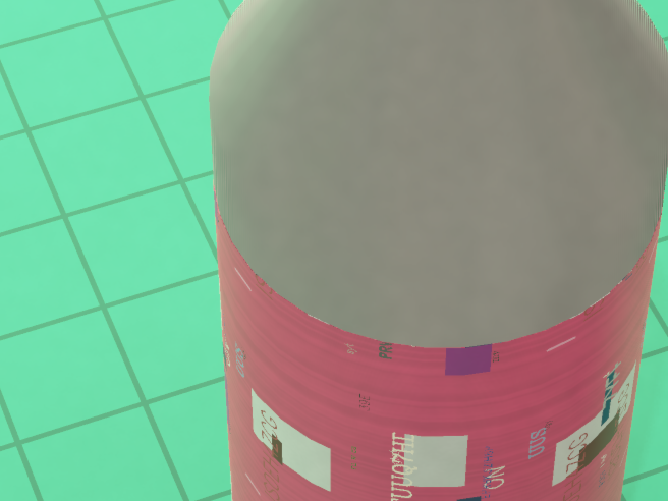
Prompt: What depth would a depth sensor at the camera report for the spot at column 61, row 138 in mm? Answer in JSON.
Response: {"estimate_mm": 563}

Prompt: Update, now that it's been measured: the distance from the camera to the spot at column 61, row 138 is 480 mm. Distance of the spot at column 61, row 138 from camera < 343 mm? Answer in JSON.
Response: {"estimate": false}

